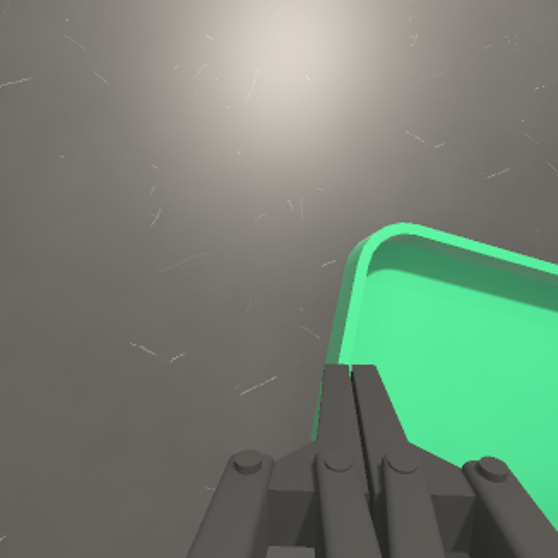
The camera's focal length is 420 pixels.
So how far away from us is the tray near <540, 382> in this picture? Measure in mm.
~266 mm.
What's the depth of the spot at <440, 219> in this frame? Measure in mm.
~271 mm.
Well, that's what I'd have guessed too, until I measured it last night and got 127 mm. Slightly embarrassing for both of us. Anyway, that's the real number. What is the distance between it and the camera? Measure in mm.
127 mm.
